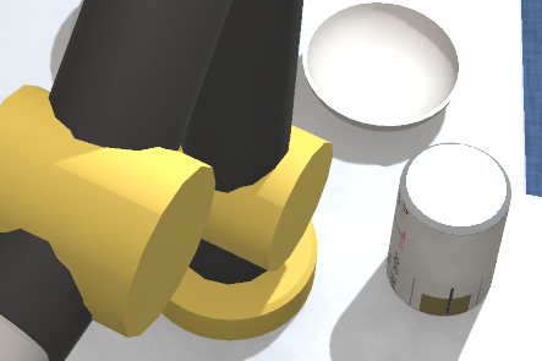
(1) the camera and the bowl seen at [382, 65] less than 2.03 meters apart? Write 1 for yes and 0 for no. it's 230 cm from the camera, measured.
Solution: 0
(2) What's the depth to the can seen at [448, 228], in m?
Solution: That's 1.99 meters.
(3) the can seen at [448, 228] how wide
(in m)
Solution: 0.1 meters wide.
